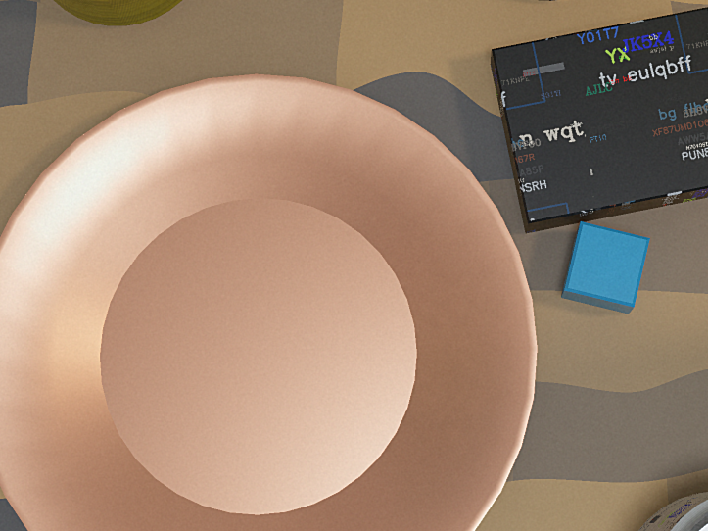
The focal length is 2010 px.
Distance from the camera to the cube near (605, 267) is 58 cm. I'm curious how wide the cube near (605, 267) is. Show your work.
Distance = 58.0 cm (your figure)
Edges: (570, 259), (641, 276)
Span in the image = √((641 − 570)² + (276 − 259)²) = 73 px
Real span = distance × span in the image / focal length = 58.0 × 73 / 2010 = 2.1 cm
